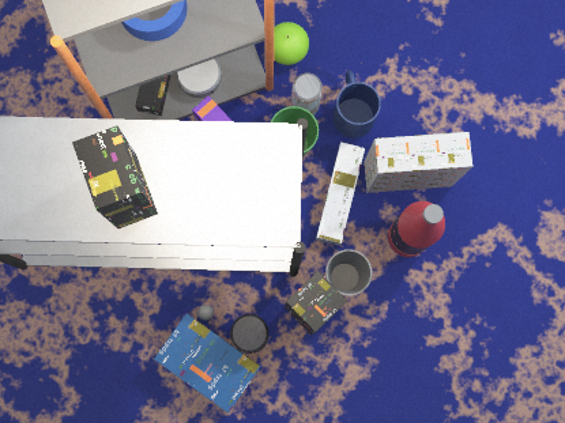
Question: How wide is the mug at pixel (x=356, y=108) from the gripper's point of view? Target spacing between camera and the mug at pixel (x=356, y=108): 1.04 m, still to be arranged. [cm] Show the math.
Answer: Depth ≈ 191.5 cm
Opposite edges: (337, 99), (378, 113)
Size in pixels = √((378 − 337)² + (113 − 99)²) = 43 px
Focal length ≈ 1010 px
True size = depth × size in pixels ÷ focal length = 191.5 × 43 ÷ 1010 = 8.2 cm
